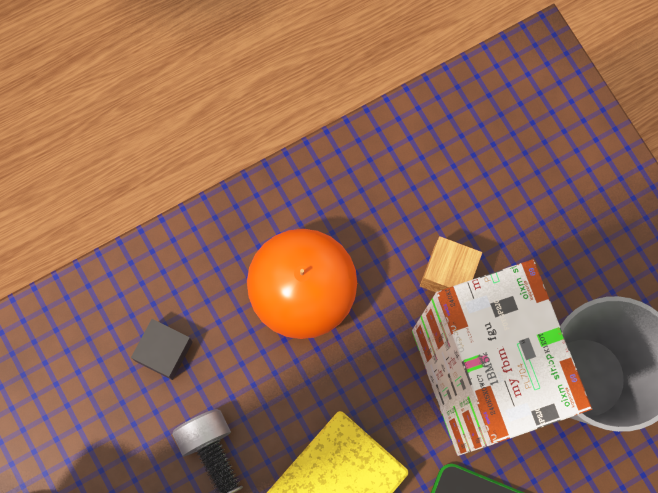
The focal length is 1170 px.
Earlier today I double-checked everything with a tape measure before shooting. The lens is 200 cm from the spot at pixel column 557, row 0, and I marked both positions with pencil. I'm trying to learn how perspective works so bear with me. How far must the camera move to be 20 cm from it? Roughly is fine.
180 cm
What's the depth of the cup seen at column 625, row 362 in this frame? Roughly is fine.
88 cm
